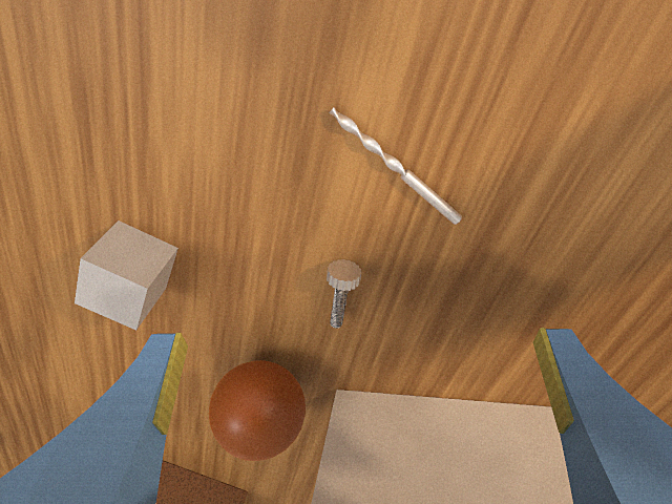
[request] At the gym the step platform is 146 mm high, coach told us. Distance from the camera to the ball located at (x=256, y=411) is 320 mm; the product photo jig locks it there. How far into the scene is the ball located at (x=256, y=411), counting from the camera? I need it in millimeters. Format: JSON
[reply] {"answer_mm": 320}
